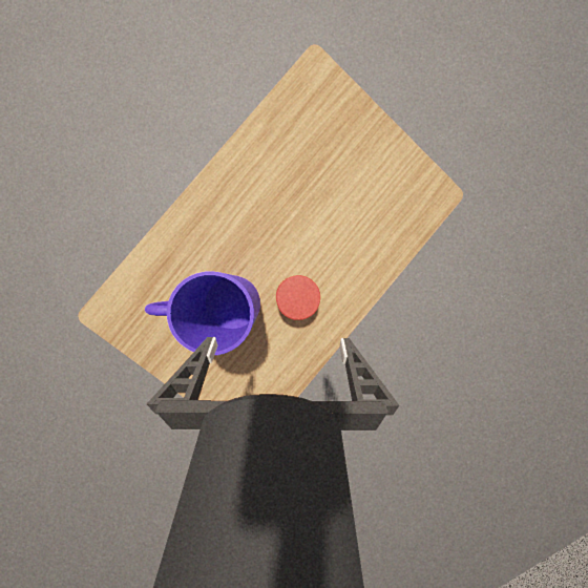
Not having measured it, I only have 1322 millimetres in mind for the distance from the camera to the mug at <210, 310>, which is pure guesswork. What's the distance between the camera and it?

284 millimetres

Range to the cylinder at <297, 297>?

267 millimetres

